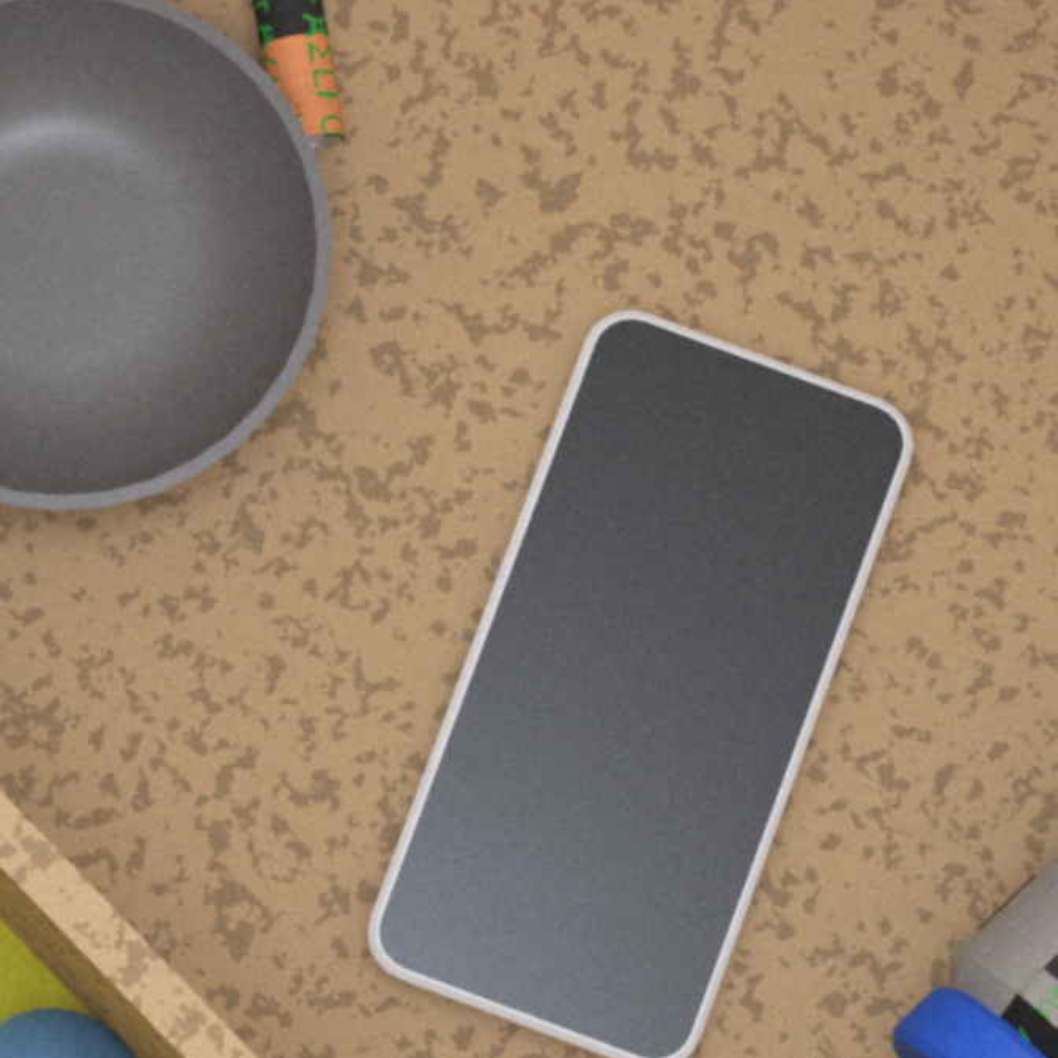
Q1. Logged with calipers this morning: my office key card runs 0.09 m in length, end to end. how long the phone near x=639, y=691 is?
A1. 0.15 m

